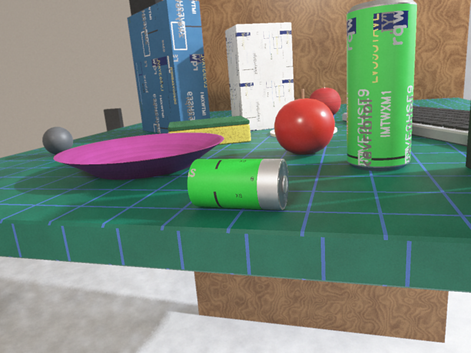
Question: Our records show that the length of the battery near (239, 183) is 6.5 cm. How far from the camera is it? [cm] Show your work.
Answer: Physical size ≈ 6.5 cm (from the question)
Edge pixels: (187, 184), (288, 184)
Size in pixels = 288 - 187 = 101 px
Focal length ≈ 370 px
Distance = focal length × physical size / size in pixels = 370 × 6.5 / 101 = 23.8 cm
